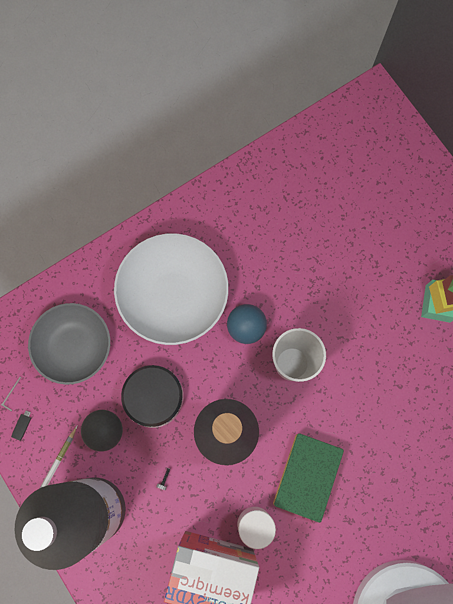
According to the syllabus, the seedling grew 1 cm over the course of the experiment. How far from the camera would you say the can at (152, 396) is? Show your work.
Physical span ≈ 8.6 cm
Edges: (124, 382), (180, 410)
Apparent span = sqrt((180 - 124)^2 + (410 - 382)^2) = 63 px
Focal length ≈ 720 px
Distance from the camera = focal length * physical span / apparent span = 720 * 8.6 / 63 = 98.3 cm
